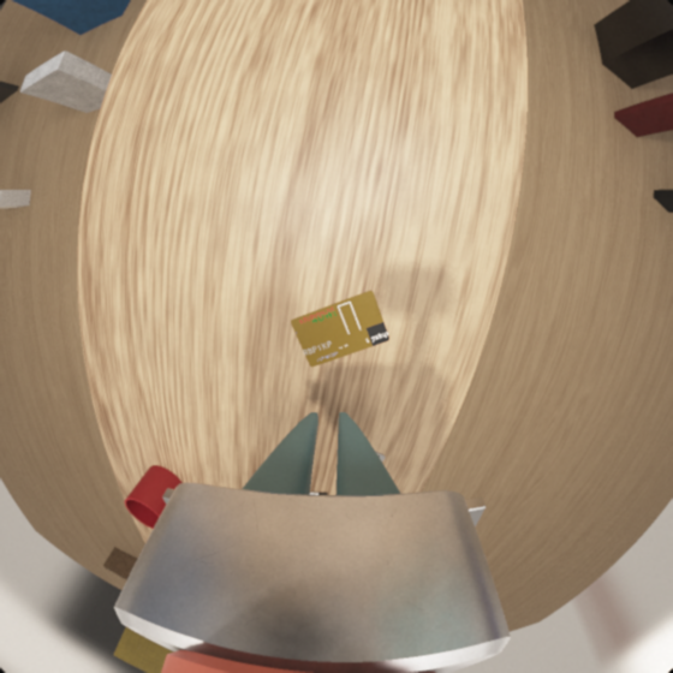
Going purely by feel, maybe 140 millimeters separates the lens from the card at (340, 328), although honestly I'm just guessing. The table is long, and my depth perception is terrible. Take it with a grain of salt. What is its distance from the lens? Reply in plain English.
Around 287 millimeters.

